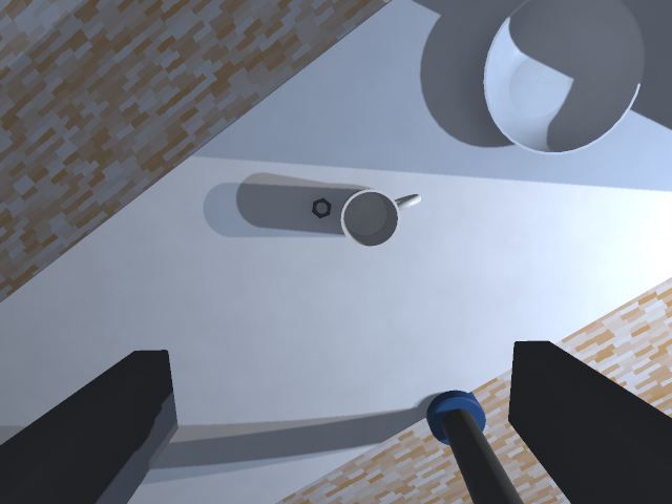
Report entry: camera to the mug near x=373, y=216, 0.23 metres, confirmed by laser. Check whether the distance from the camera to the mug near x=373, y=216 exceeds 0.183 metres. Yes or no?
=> Yes.
